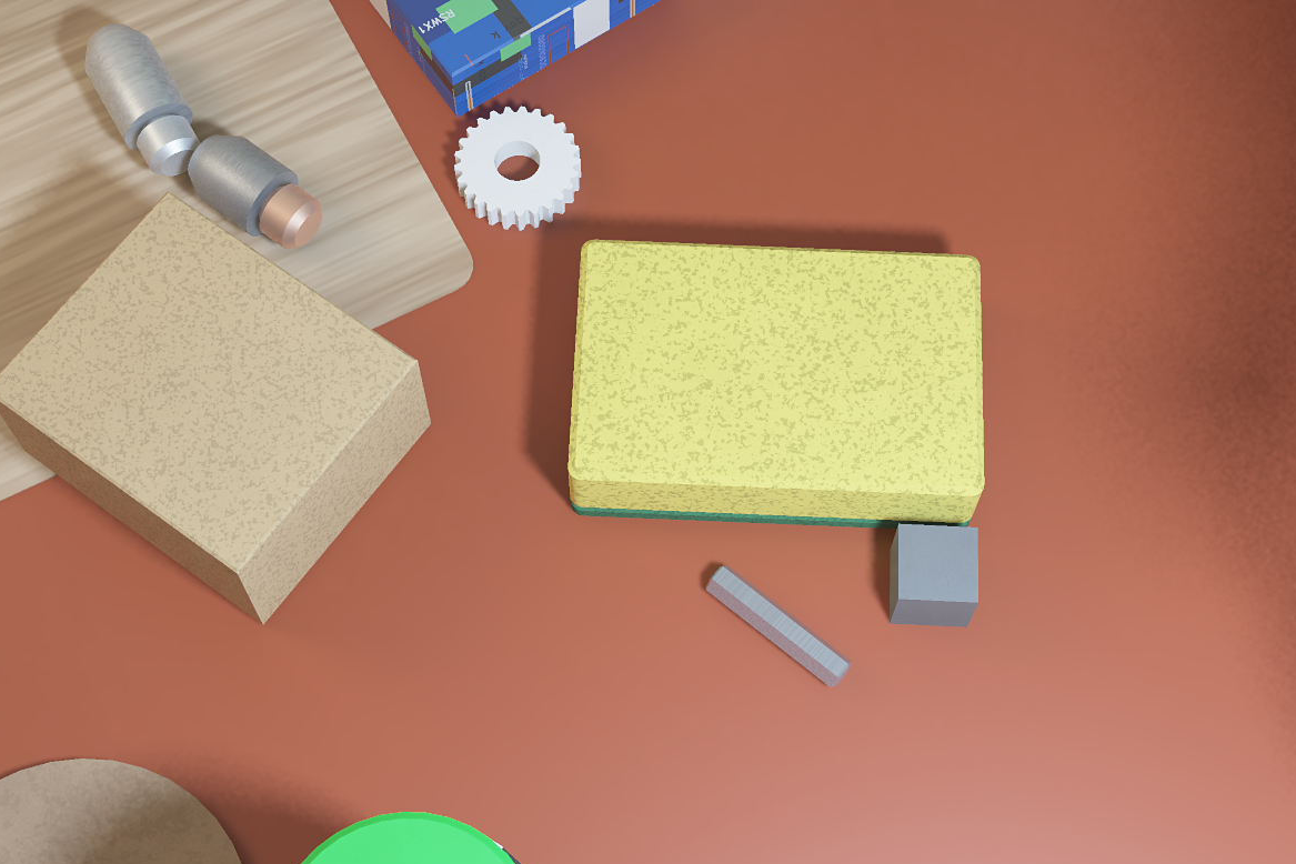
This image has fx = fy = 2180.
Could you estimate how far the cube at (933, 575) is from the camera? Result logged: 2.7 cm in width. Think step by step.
Physical size = 2.7 cm (from the question)
Edge pixels: (890, 575), (977, 575)
Apparent size = 977 − 890 = 87 px
Depth = focal length × physical size / apparent size = 2180 × 2.7 / 87 = 67.7 cm
